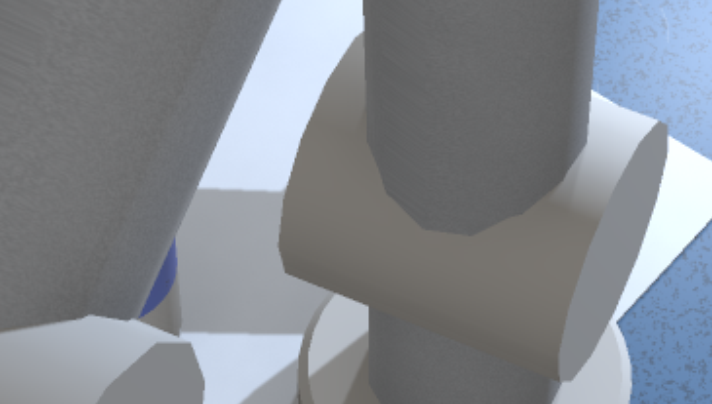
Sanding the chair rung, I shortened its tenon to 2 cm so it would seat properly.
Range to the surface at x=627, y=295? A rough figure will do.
Somewhere near 108 cm.
